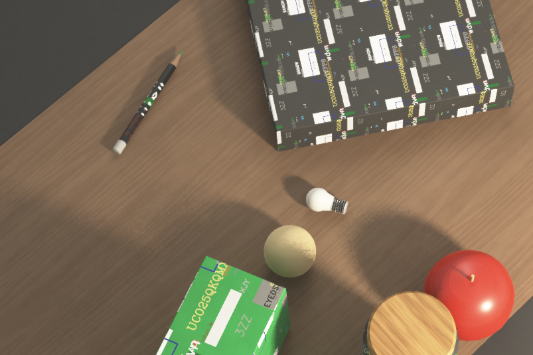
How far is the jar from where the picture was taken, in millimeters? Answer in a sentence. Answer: The camera sees the jar at a depth of 1029 millimetres.
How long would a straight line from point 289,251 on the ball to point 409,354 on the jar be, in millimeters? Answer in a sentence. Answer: Taking depth into account, point 289,251 on the ball and point 409,354 on the jar are 158 millimetres apart.
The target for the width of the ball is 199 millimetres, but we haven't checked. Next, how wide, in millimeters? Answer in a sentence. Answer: Measured across, the ball comes to 41 millimetres.
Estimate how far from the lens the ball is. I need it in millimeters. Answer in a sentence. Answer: The depth of the ball is 1135 millimetres.
